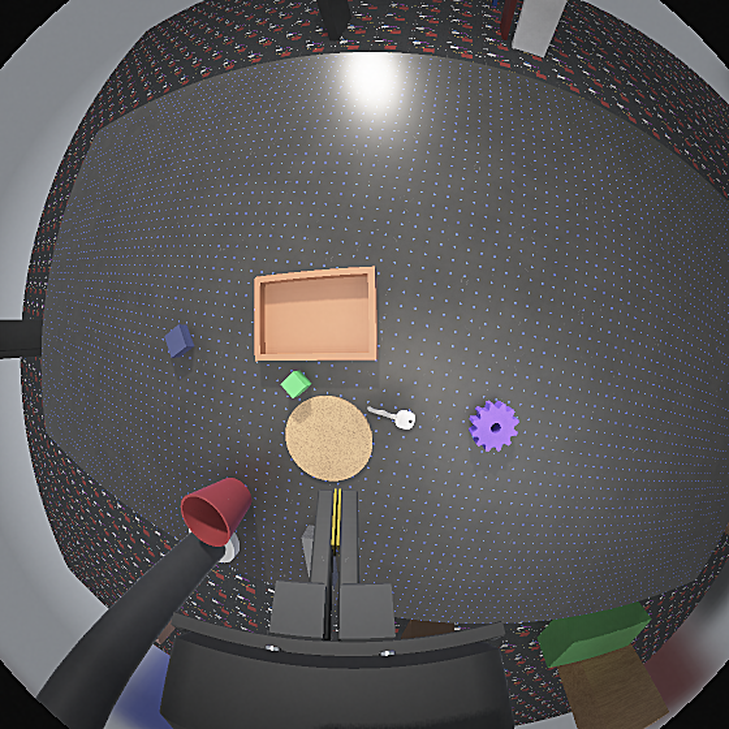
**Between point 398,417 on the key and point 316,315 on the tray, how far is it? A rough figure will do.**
14 cm

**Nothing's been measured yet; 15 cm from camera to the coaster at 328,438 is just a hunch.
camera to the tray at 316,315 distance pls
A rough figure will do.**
32 cm

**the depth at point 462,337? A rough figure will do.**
30 cm

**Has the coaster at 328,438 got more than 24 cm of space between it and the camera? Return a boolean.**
true

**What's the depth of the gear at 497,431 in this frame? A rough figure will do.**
28 cm

